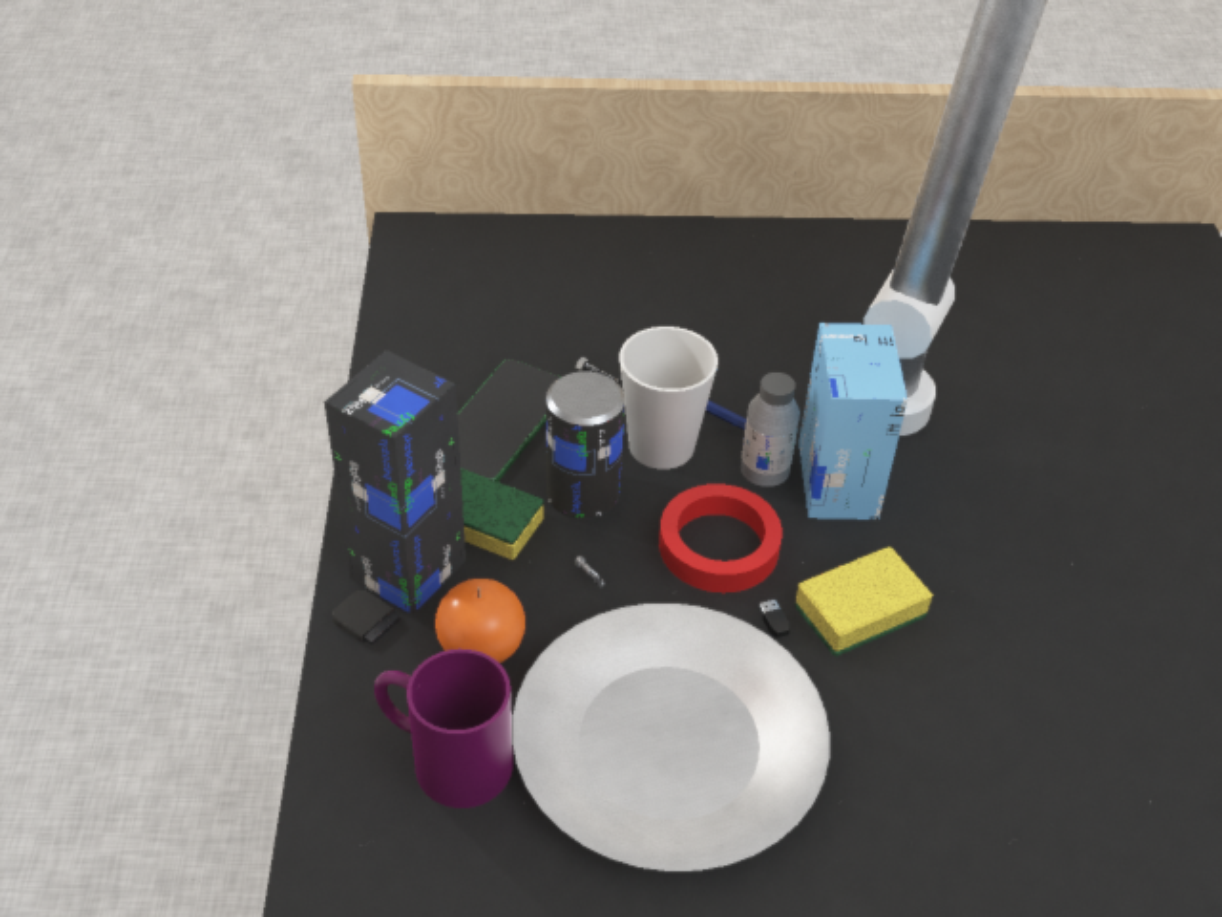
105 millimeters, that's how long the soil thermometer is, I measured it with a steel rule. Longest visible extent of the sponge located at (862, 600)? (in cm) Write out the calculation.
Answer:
Depth: about 118.5 cm
Endpoints: (809, 623), (915, 577)
Apparent span = sqrt((915 - 809)^2 + (623 - 577)^2) = 116 px
Focal length: about 1430 px
True span = depth * apparent span / focal length = 118.5 * 116 / 1430 = 9.6 cm
